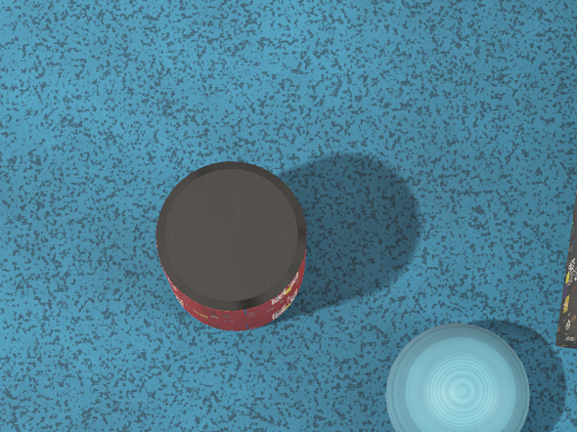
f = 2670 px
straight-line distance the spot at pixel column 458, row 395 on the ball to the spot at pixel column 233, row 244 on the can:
13.1 cm
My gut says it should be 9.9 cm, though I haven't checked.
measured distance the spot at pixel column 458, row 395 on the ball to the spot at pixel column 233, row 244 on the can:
13.1 cm
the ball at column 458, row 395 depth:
120.9 cm
